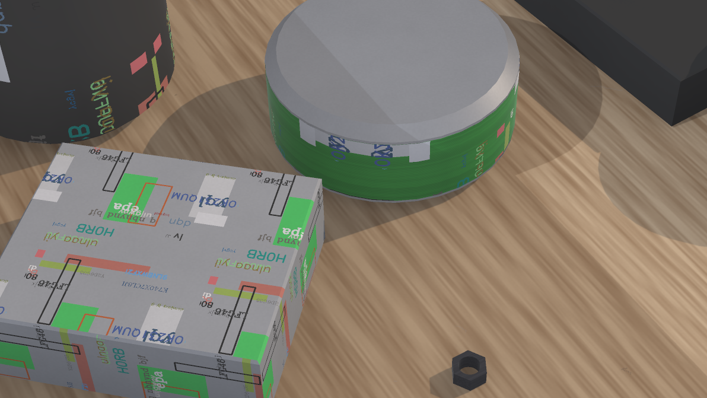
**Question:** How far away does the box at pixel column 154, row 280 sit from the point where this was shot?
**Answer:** Around 38 cm

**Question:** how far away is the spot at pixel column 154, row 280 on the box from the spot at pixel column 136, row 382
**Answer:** Around 2.9 cm

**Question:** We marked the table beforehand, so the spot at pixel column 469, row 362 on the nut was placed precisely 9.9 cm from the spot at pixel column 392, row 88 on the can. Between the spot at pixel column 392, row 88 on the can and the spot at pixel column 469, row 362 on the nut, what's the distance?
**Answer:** 9.9 cm

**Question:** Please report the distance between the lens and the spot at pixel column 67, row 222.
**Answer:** Around 42.2 cm

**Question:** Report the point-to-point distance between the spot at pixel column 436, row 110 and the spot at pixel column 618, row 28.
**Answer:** Around 9.3 cm

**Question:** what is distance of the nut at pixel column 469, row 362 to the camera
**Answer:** Around 41.4 cm

